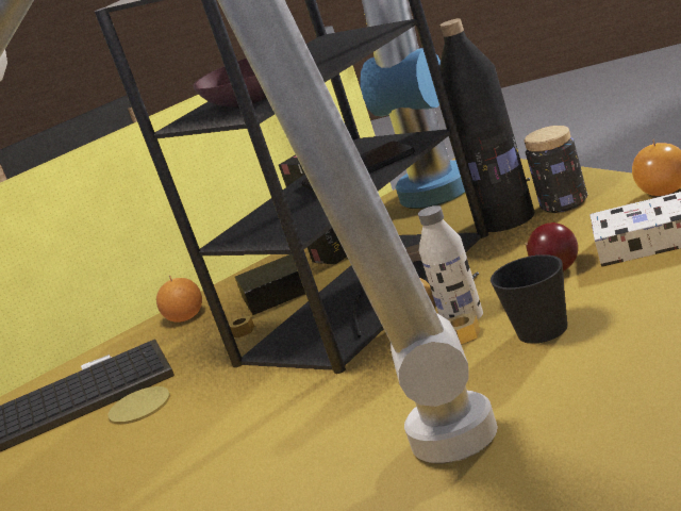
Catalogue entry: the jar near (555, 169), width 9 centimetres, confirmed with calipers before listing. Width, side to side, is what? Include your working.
True size = 9.0 cm (as stated)
No estimate is needed, so the answer is 9.0 cm.
